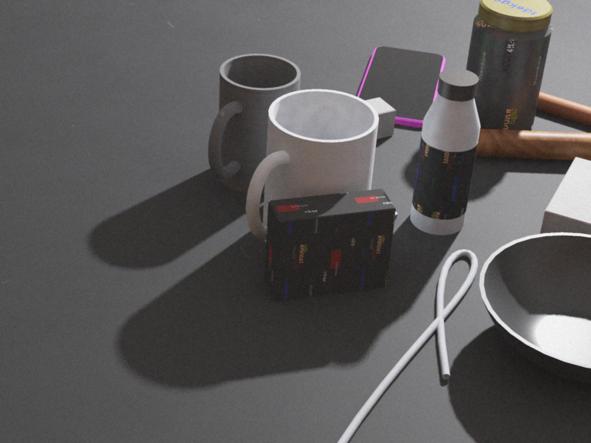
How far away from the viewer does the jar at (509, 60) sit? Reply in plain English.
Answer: About 102.3 cm from the camera.
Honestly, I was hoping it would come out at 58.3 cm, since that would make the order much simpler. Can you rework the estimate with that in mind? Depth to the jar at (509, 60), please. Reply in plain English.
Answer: Approximately 102.3 cm.
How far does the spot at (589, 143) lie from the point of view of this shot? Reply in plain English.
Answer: Its depth is about 102.6 cm.
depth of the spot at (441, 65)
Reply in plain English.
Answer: About 117.3 cm from the camera.
